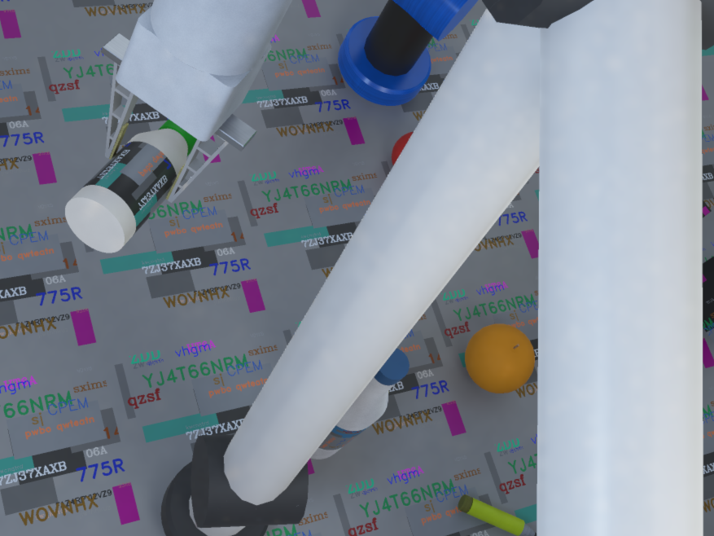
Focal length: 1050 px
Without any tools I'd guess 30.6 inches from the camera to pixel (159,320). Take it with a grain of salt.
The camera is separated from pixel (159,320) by 43.9 inches.
